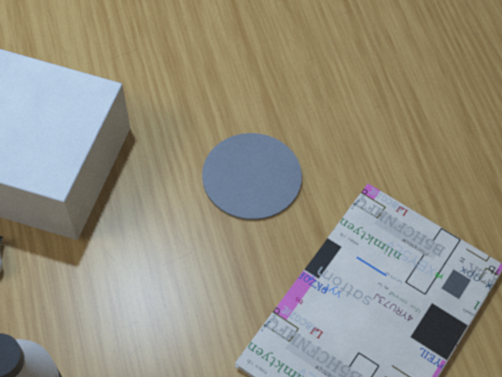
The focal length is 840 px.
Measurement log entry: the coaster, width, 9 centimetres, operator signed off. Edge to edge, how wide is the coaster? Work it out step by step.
Physical span = 9.0 cm (your figure)
So the width is 9.0 cm.
